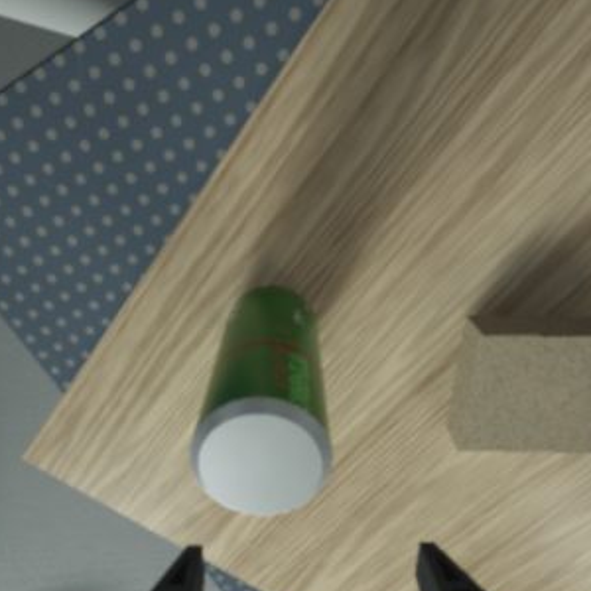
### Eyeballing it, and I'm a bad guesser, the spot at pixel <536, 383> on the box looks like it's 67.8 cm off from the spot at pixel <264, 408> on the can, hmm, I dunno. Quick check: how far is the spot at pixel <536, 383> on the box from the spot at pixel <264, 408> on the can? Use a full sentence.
The 3D distance between the spot at pixel <536, 383> on the box and the spot at pixel <264, 408> on the can comes to 18.4 cm.

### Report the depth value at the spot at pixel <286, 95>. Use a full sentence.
The distance between the lens and the spot at pixel <286, 95> is 27.3 cm.

